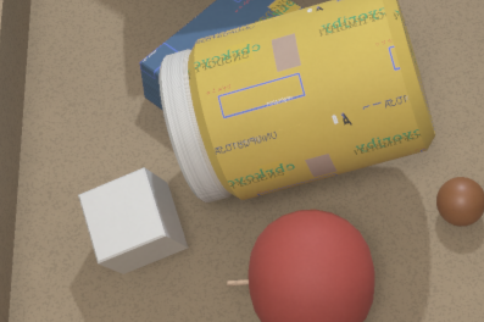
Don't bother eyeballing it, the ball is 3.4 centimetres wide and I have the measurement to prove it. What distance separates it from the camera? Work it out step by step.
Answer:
True size = 3.4 cm, as given
Endpoints: (443, 184), (479, 219)
Apparent size = √((479 - 443)² + (219 - 184)²) = 50 px
Focal length ≈ 1240 px
Distance from the camera = focal length × true size / apparent size = 1240 × 3.4 / 50 = 84.3 cm
